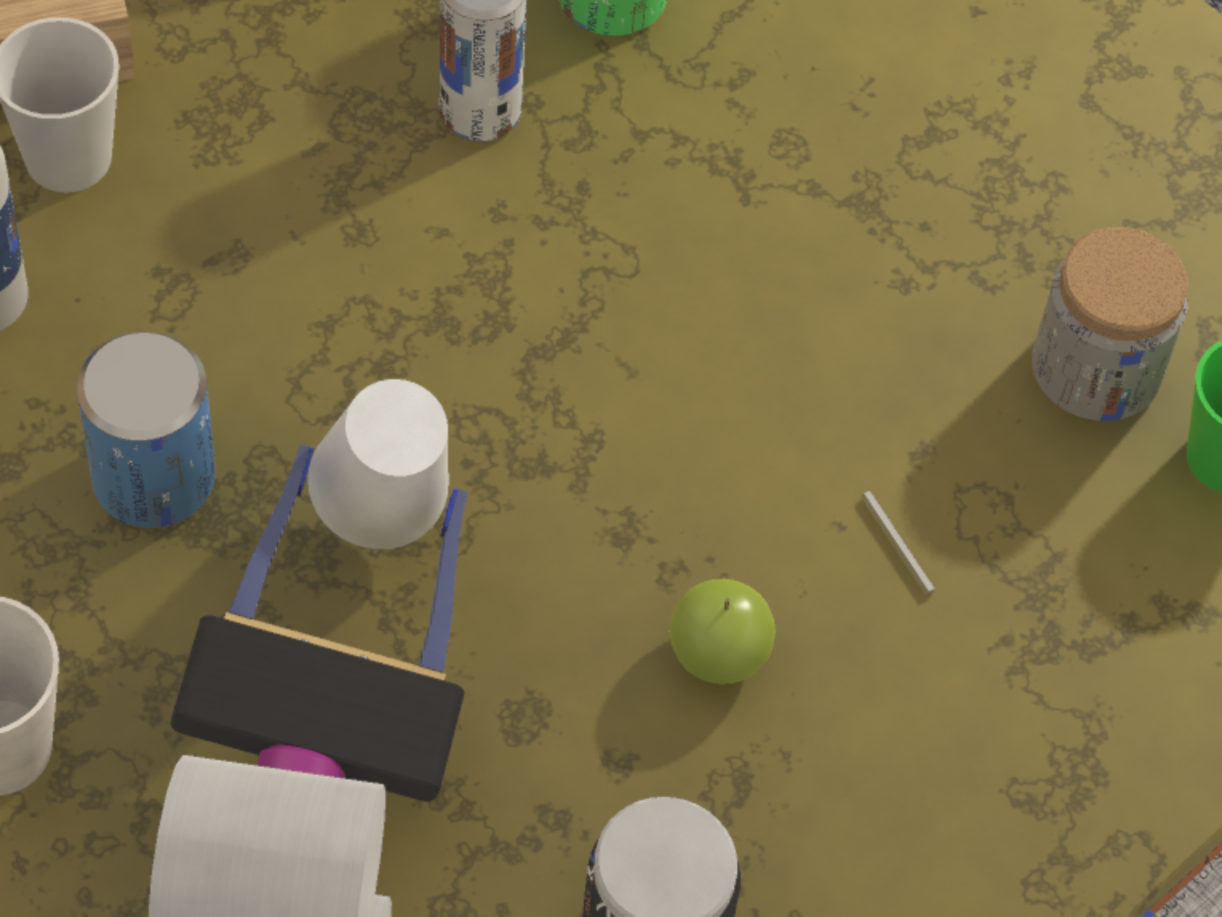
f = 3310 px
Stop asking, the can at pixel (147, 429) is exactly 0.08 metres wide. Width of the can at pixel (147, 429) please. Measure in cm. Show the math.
Physical size = 8.0 cm, as given
There's nothing to calculate: the width is 8.0 cm.
